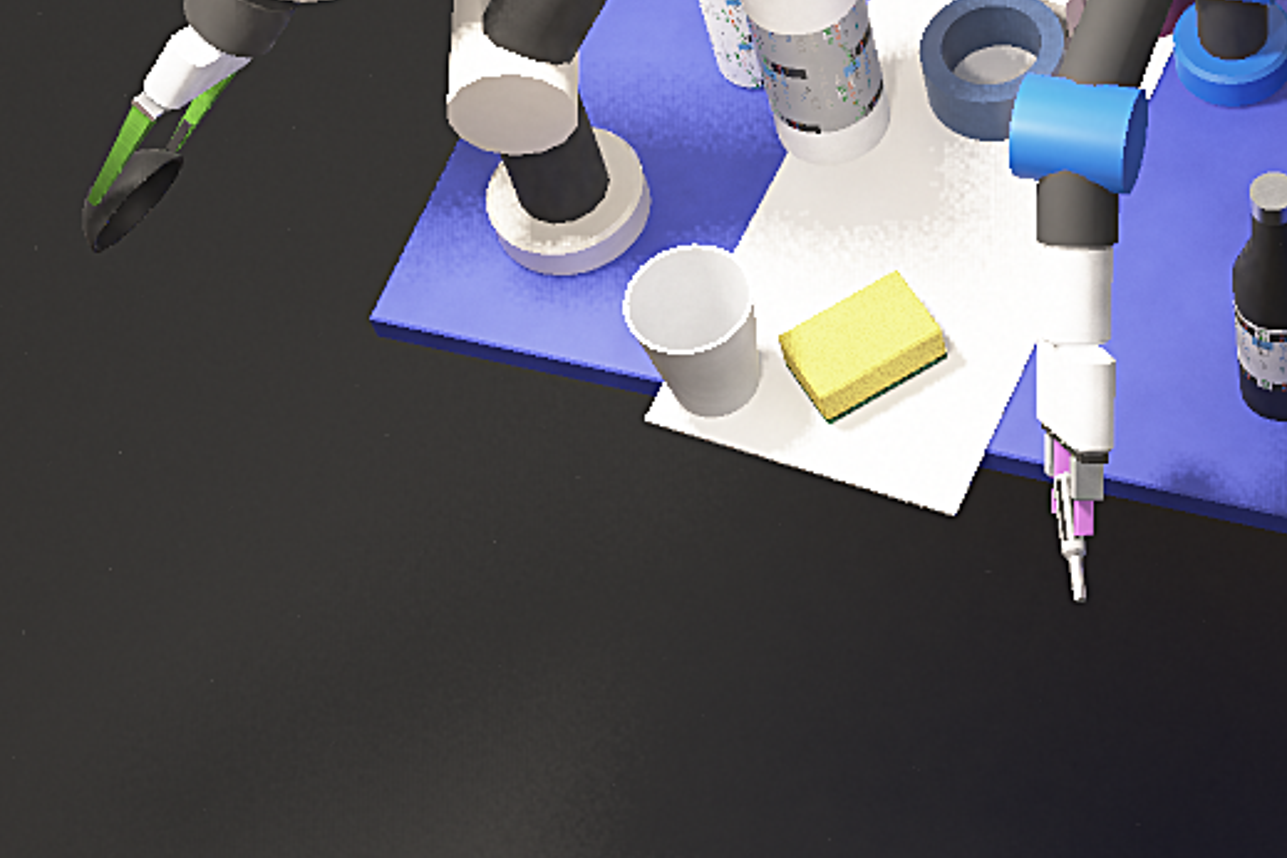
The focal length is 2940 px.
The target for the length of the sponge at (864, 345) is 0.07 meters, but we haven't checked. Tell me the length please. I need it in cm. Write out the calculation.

Distance from the camera: about 208.1 cm
Edges: (799, 382), (926, 310)
Size in the image = sqrt((926 - 799)^2 + (382 - 310)^2) = 146 px
Actual size = distance from the camera * size in the image / focal length = 208.1 * 146 / 2940 = 10.3 cm
